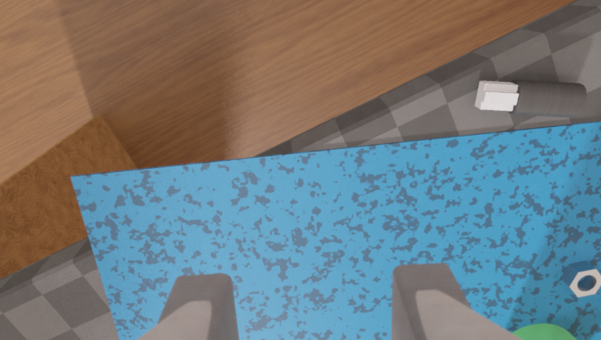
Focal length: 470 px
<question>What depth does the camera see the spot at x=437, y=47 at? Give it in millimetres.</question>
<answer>1003 mm.</answer>
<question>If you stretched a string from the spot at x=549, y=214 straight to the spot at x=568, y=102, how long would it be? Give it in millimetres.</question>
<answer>64 mm.</answer>
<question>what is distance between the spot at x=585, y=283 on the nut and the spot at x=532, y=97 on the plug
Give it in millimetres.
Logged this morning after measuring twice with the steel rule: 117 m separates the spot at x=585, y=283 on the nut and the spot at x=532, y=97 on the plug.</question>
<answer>About 117 mm, going by the photo. Is 117 m a typo?</answer>
